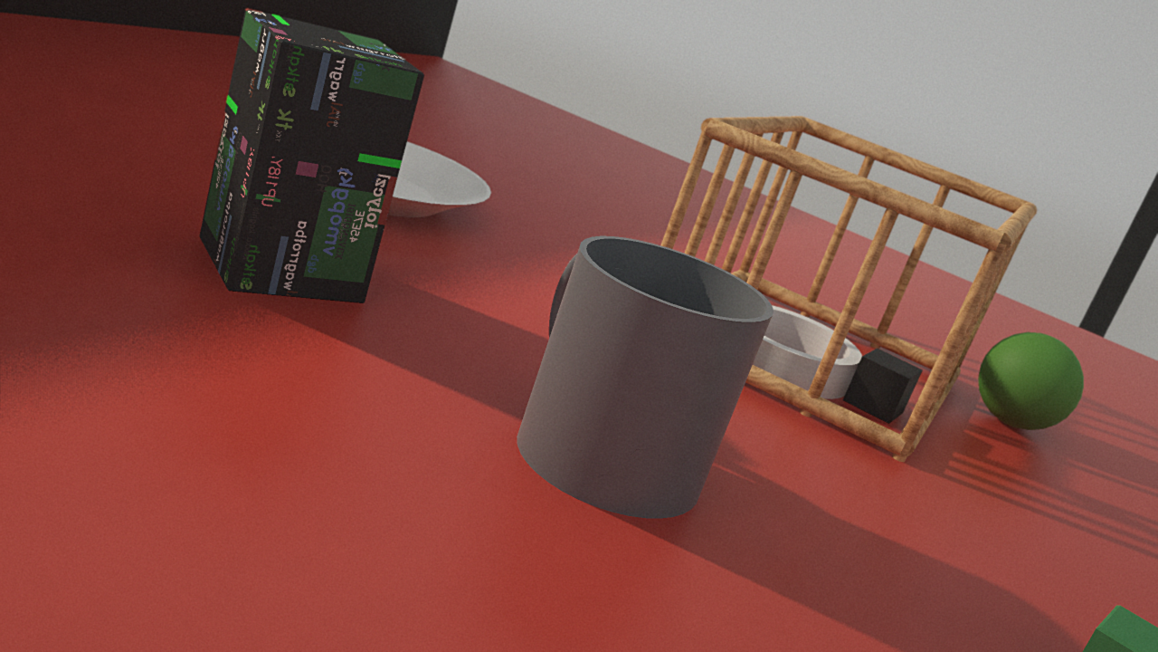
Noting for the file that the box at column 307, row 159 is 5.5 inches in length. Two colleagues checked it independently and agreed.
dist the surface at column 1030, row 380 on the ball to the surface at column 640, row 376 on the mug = 15 inches
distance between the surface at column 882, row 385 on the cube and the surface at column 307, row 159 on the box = 14.4 inches
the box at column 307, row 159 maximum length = 5.5 inches
